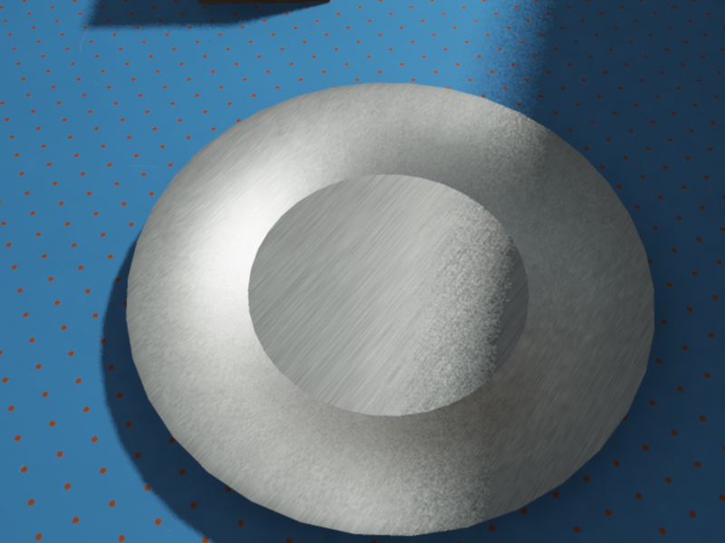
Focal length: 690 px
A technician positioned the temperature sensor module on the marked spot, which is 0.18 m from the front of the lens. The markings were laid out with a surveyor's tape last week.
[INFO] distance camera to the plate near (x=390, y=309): 0.22 m
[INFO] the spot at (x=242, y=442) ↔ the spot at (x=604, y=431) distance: 0.1 m
